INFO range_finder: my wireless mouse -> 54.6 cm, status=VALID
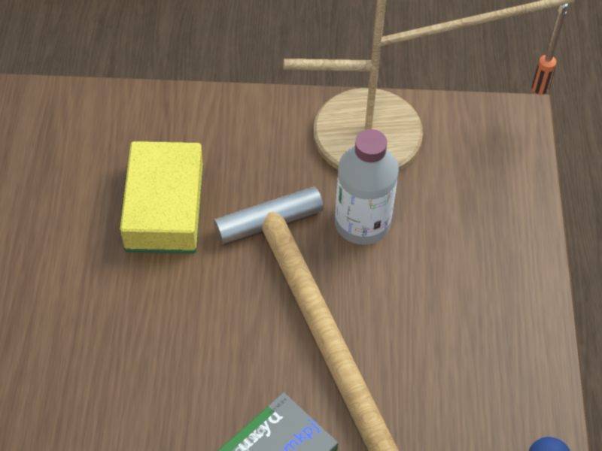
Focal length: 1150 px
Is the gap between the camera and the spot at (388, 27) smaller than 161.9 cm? no
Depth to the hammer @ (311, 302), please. 110.5 cm
